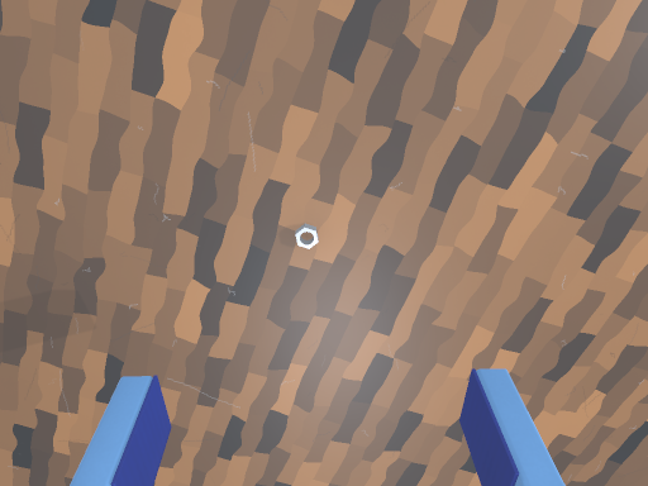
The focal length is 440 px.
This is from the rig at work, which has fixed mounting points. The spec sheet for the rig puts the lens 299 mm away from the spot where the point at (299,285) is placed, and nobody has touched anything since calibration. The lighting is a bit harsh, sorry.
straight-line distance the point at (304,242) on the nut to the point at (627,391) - 280 mm
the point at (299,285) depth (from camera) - 299 mm
